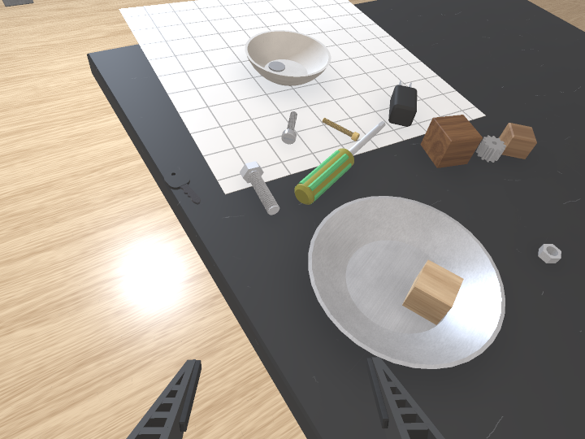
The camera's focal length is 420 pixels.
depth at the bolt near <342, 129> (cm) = 47
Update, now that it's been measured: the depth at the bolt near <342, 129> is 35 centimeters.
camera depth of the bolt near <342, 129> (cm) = 35
